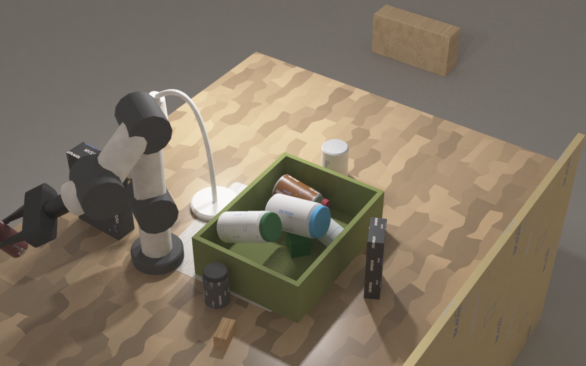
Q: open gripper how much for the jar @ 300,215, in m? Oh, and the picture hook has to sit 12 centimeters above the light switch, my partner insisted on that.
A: About 0.08 m.
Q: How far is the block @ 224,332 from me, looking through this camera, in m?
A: About 2.08 m.
